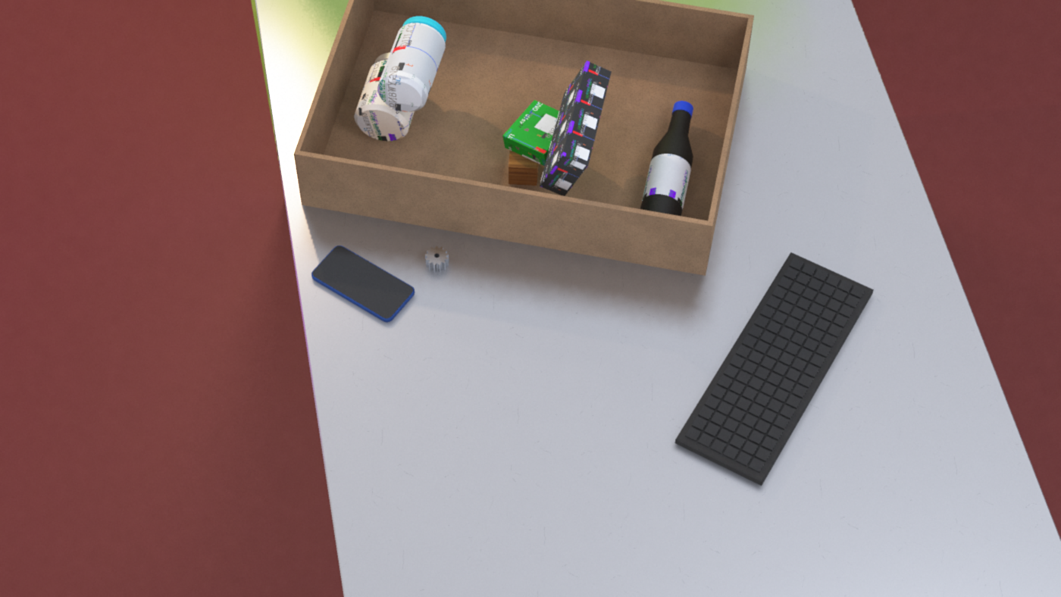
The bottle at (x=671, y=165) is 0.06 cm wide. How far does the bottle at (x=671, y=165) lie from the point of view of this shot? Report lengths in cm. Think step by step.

0.06 cm can't be right, so I'll go by the picture.
True size ≈ 5.8 cm
Opposite edges: (652, 153), (692, 161)
Size in pixels = √((692 - 652)² + (161 - 153)²) = 41 px
Focal length ≈ 1890 px
Distance = focal length · true size / size in pixels = 1890 · 5.8 / 41 = 267.4 cm
